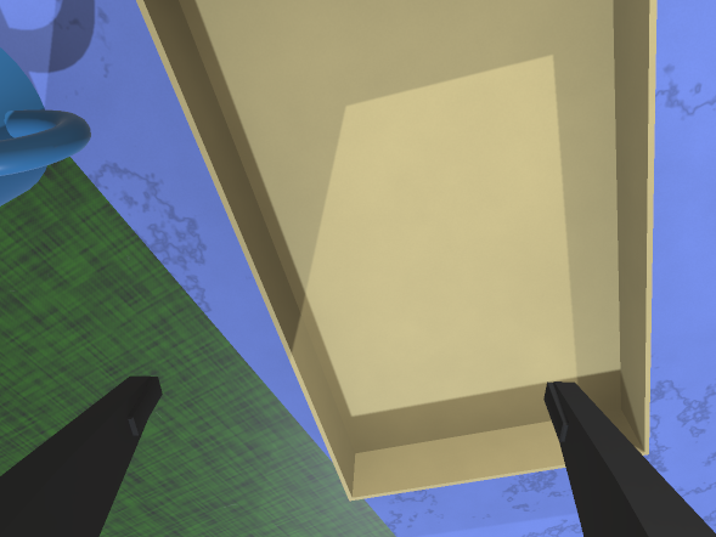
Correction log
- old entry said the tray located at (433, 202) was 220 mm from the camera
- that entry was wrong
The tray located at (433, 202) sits 221 mm from the camera.
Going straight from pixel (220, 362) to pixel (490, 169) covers 170 mm.
